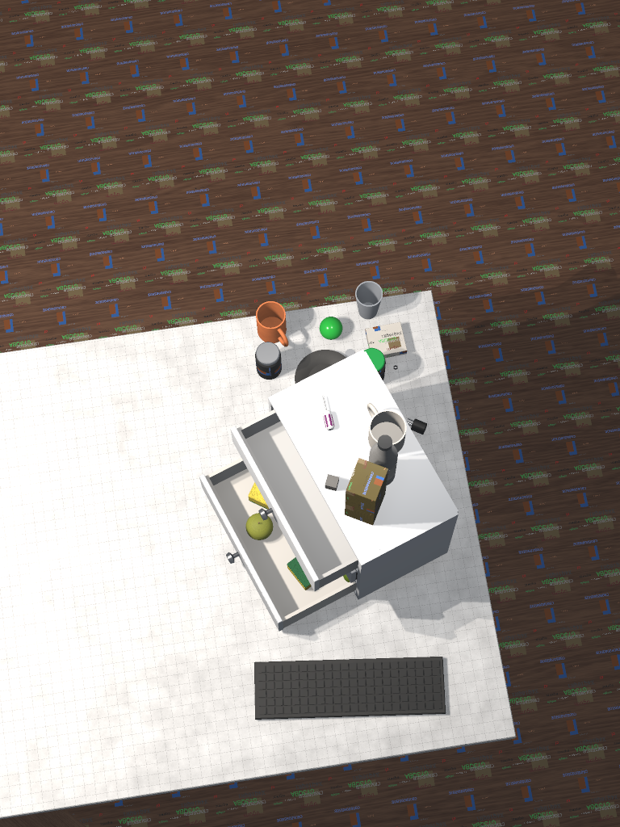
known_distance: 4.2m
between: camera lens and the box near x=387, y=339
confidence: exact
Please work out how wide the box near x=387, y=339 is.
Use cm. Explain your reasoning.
Distance ≈ 420.0 cm (from the question)
Edges: (368, 344), (404, 337)
Size in the image = sqrt((404 - 368)^2 + (344 - 337)^2) = 37 px
Focal length ≈ 1730 px
True size = distance * size in the image / focal length = 420.0 * 37 / 1730 = 9.0 cm
